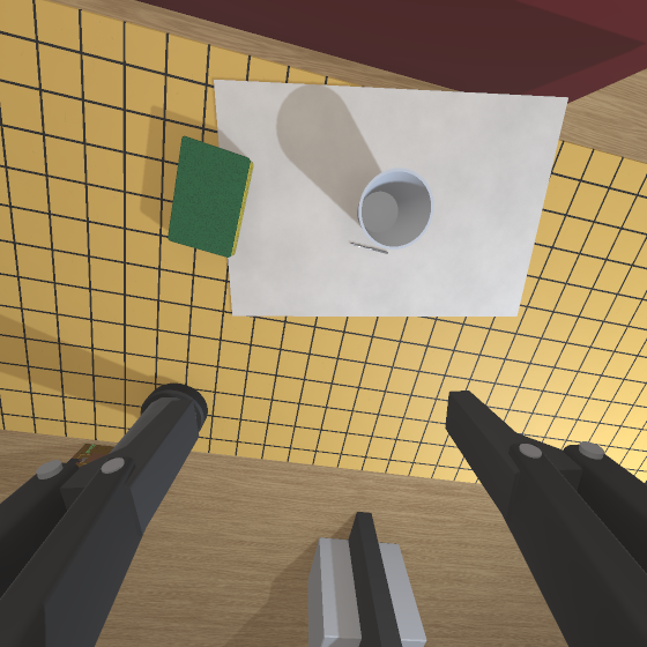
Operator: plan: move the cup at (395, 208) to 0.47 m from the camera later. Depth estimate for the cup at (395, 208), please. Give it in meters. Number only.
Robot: 0.384
